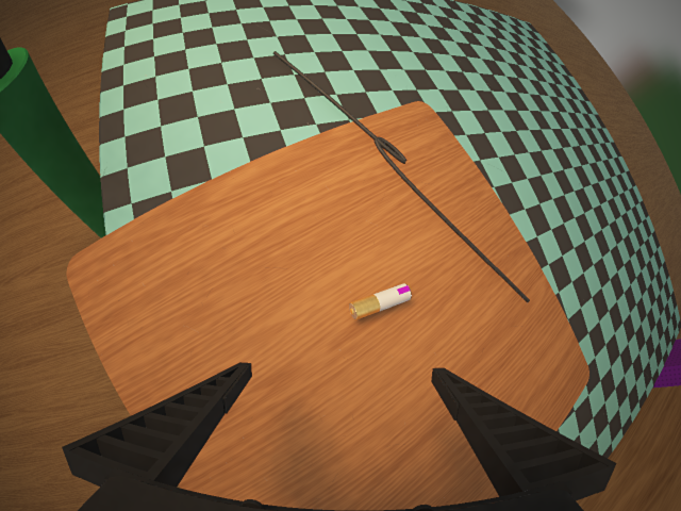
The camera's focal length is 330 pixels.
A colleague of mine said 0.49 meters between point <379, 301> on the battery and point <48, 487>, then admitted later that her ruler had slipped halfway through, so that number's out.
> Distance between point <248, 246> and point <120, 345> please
about 0.126 meters
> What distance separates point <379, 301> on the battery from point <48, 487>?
about 1.092 meters
